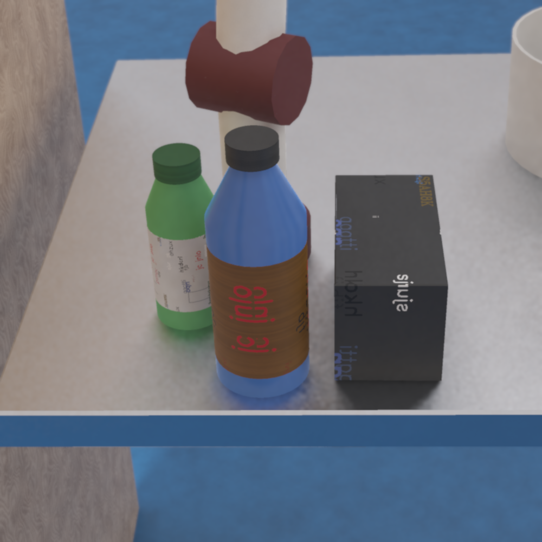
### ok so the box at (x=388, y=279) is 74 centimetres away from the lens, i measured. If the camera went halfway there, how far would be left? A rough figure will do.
37 centimetres.

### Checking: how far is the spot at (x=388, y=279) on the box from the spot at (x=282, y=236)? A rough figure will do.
9 centimetres.

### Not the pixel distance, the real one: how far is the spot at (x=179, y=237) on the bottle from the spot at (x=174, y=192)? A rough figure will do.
3 centimetres.

